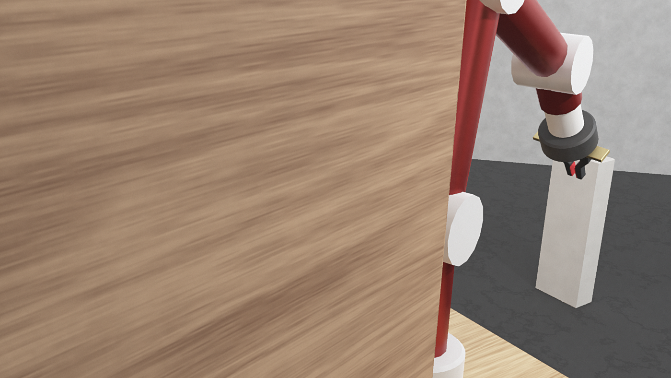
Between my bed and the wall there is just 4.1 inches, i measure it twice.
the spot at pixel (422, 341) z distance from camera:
24.7 inches
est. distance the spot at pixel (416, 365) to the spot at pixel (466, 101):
10.1 inches
